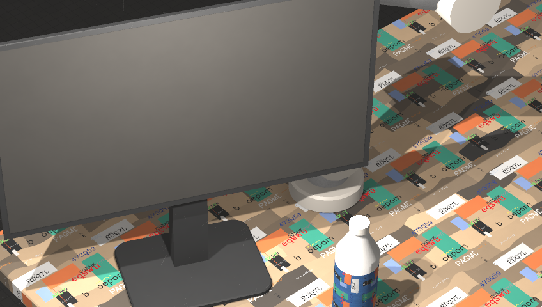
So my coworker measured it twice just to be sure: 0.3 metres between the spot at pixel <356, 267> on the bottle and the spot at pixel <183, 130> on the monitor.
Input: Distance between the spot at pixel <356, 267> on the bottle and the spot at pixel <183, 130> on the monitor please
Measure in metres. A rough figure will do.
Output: 0.3 metres
